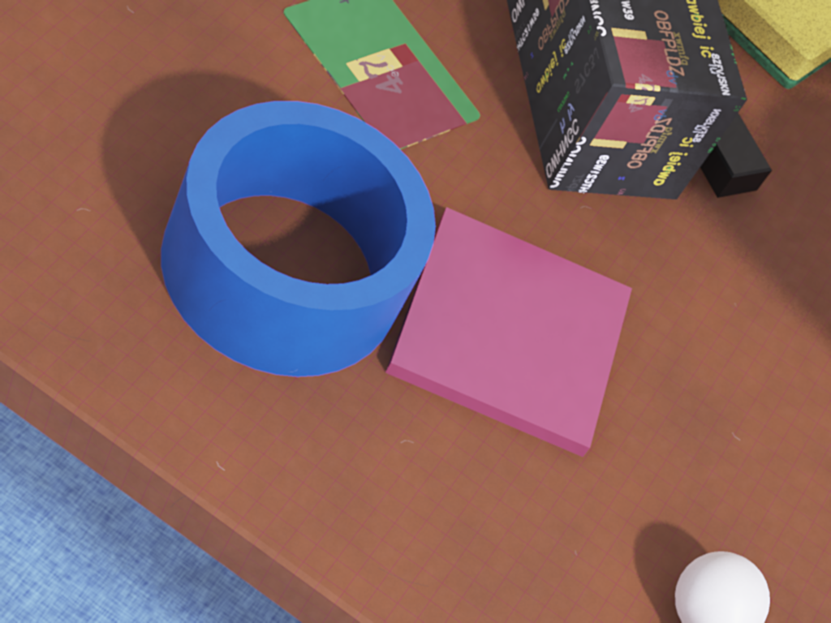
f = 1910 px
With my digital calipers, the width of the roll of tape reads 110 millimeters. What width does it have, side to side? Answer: 110 millimeters.
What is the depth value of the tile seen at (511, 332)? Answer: 902 millimeters.
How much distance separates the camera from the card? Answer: 981 millimeters.
